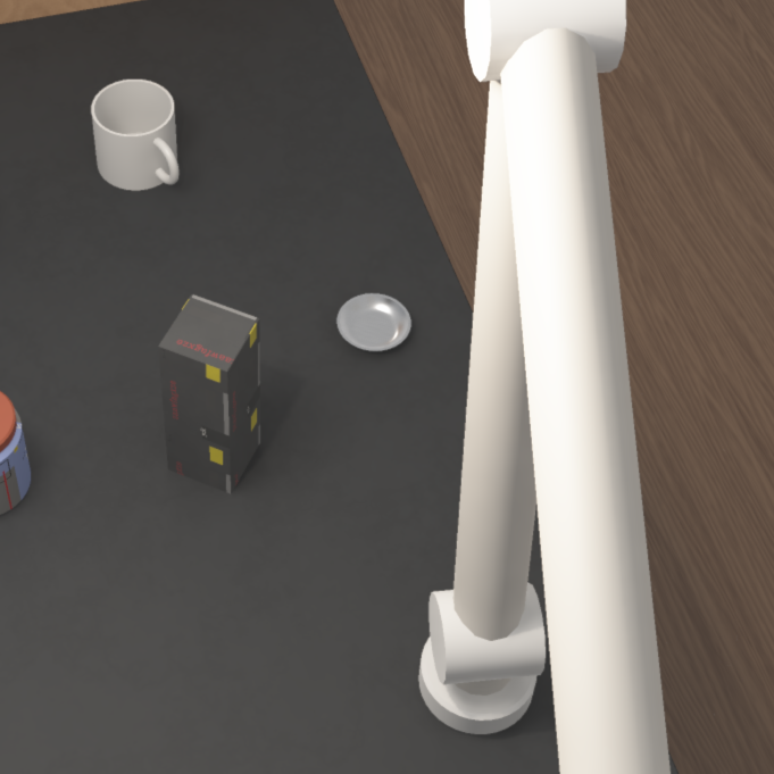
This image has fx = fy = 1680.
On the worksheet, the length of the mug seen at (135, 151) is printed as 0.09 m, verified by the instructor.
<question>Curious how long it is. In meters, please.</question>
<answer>0.09 m.</answer>
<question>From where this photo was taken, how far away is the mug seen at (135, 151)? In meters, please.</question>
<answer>Roughly 1.33 m.</answer>
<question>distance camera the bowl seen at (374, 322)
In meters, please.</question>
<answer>Roughly 1.28 m.</answer>
